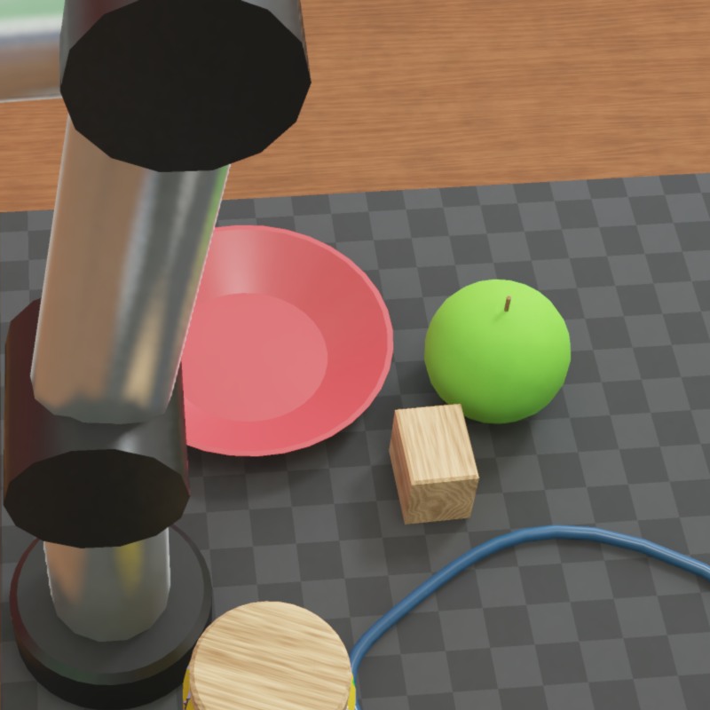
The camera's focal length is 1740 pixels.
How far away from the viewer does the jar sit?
Looks like 719 millimetres.

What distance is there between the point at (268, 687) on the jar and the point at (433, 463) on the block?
~194 millimetres

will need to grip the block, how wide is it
Close to 42 millimetres.

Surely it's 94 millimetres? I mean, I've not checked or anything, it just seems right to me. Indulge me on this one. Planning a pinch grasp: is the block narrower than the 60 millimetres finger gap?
yes

